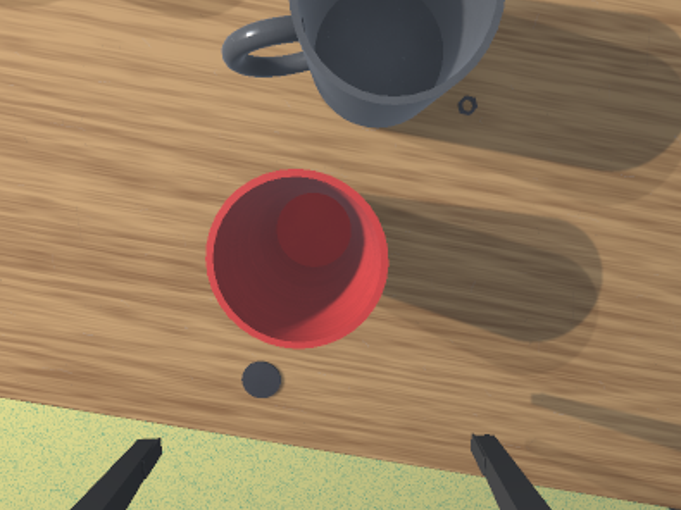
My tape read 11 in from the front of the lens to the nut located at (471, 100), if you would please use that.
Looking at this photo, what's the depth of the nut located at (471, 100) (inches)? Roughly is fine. 11
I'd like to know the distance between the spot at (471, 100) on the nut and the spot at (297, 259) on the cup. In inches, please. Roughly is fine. 5
